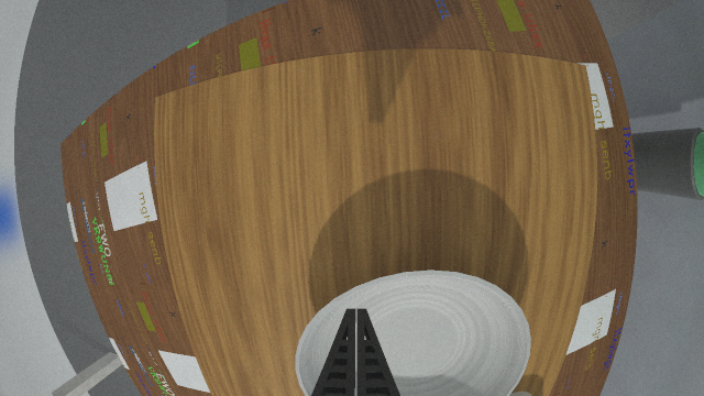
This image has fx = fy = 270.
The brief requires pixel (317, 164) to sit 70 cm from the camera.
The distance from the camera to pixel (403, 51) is 18 cm.
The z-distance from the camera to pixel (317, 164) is 19.8 cm.
